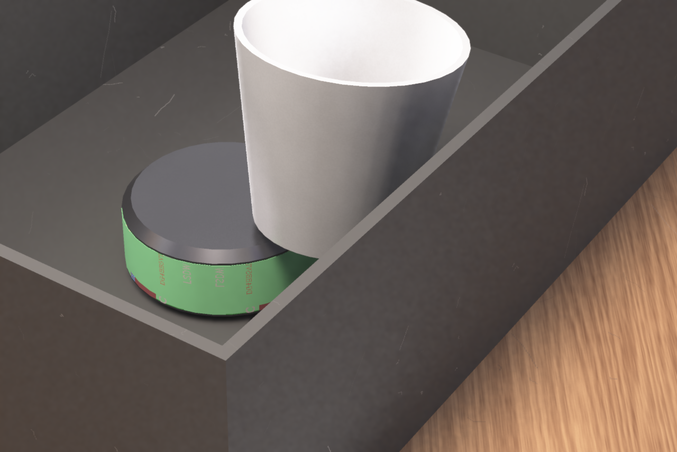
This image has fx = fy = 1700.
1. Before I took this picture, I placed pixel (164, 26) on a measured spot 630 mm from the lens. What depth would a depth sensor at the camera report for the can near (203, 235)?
496 mm
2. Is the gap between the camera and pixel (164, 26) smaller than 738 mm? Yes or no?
yes
